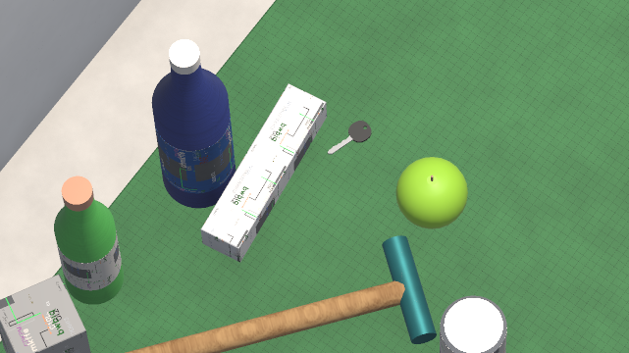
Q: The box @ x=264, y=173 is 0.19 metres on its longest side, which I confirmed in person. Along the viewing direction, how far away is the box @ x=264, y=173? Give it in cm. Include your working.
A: Real size = 19.0 cm (as stated)
Edges: (217, 250), (310, 95)
Apparent size = √((310 - 217)² + (250 - 95)²) = 181 px
Focal length ≈ 3970 px
Depth = focal length × real size / apparent size = 3970 × 19.0 / 181 = 416.7 cm
